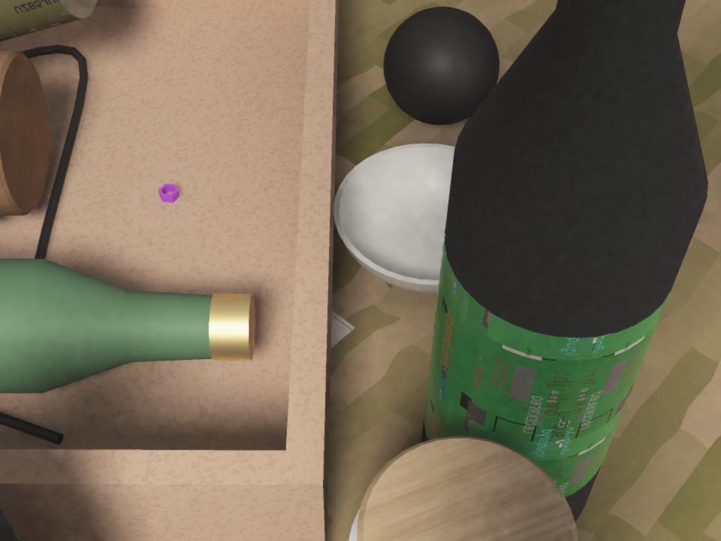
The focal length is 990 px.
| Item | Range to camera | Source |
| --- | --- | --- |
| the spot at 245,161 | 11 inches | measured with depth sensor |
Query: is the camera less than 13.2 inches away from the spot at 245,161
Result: Yep
